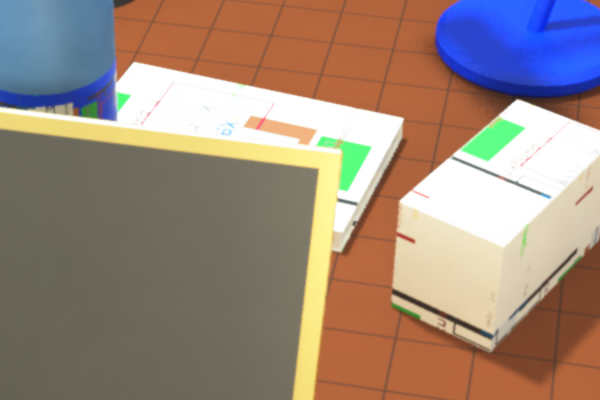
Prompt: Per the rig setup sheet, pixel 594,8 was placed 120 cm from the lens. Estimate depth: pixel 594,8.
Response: 120 cm

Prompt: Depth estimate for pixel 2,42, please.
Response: 83 cm

